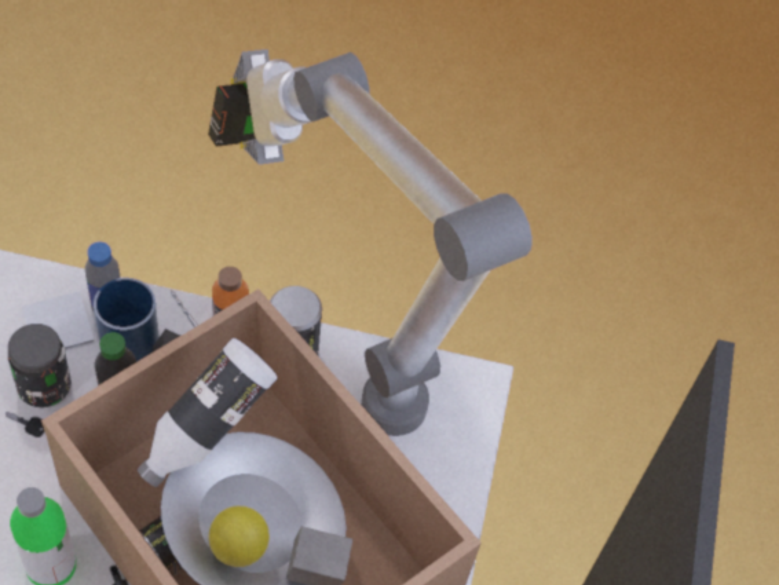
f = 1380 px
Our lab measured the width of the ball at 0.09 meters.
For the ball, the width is 0.09 meters.
